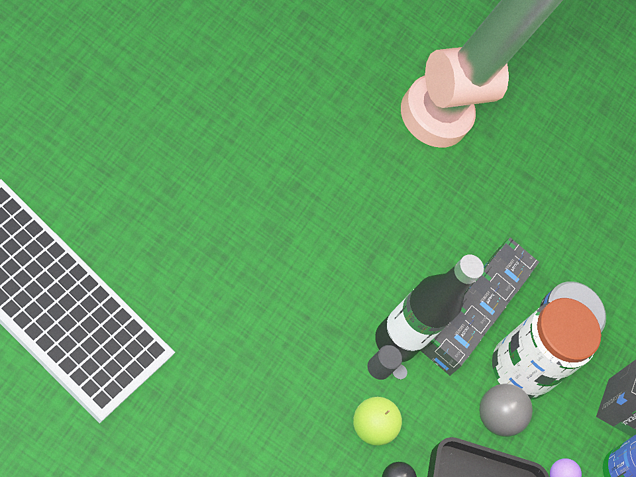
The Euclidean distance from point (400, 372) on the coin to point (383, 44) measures 0.5 metres.
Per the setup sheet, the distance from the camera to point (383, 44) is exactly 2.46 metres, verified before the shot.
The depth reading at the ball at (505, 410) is 2.18 metres.
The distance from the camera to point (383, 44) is 2.46 metres.
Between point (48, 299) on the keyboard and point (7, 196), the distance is 0.15 metres.
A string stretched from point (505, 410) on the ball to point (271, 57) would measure 0.61 metres.
